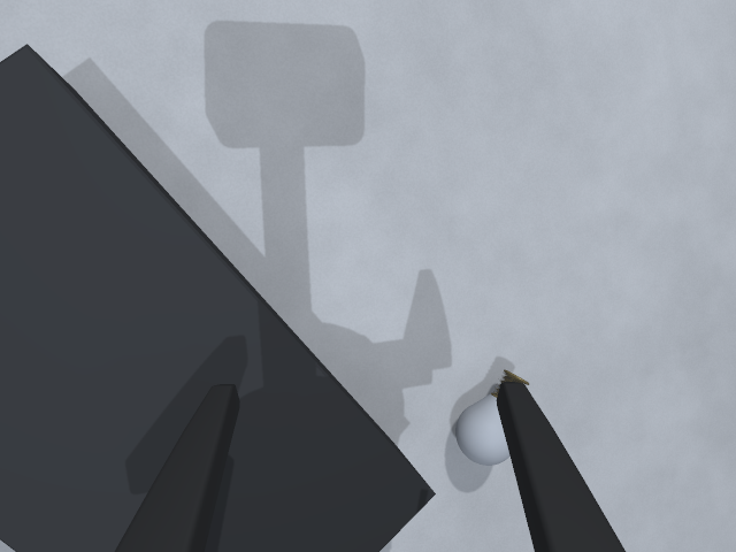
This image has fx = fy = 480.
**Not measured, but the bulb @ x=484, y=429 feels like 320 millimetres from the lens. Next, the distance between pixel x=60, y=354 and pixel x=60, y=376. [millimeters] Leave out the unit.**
6

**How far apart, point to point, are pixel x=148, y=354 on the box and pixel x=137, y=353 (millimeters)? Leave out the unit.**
3

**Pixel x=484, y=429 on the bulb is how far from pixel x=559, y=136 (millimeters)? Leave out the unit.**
129

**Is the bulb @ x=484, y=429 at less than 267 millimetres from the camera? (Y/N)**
Y

